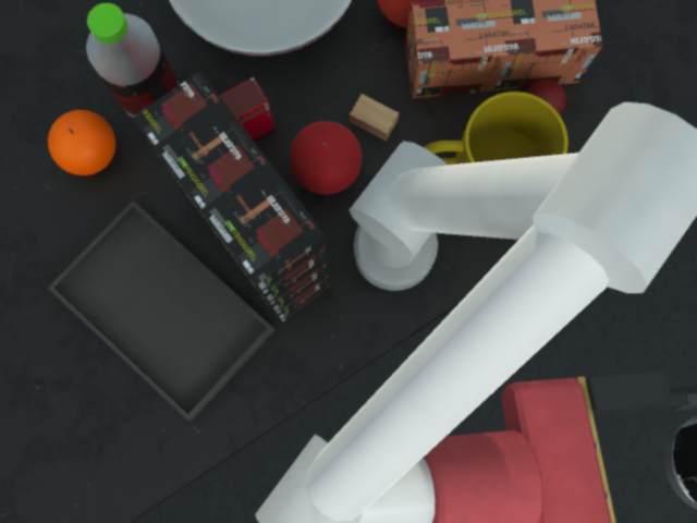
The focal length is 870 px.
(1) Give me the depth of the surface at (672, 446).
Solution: 691 mm
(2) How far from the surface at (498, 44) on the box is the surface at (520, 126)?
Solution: 93 mm
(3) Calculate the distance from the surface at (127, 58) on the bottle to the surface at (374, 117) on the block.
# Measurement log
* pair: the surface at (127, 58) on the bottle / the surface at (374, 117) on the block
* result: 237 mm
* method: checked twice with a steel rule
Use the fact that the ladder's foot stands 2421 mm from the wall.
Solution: 237 mm
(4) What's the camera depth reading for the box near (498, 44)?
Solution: 781 mm
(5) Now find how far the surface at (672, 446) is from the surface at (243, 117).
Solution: 457 mm
